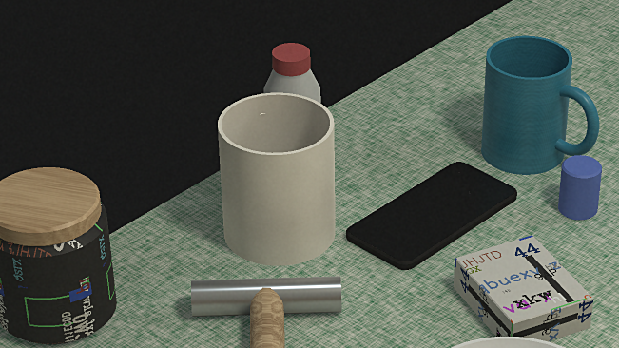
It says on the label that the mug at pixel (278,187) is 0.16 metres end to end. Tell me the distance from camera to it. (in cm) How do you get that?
True size ~ 16.0 cm (from the question)
Edge pixels: (275, 93), (277, 265)
Size in the image = sqrt((277 - 275)**2 + (265 - 93)**2) = 172 px
Focal length ~ 1730 px
Distance = focal length * true size / size in the image = 1730 * 16.0 / 172 = 160.9 cm
